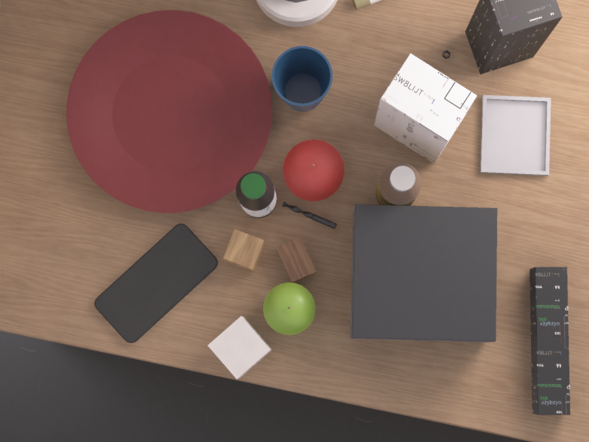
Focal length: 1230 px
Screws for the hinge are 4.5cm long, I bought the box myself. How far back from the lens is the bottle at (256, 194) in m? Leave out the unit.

1.48

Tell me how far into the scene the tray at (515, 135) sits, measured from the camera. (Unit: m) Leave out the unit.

1.62

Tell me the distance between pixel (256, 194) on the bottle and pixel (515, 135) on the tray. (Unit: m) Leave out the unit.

0.37

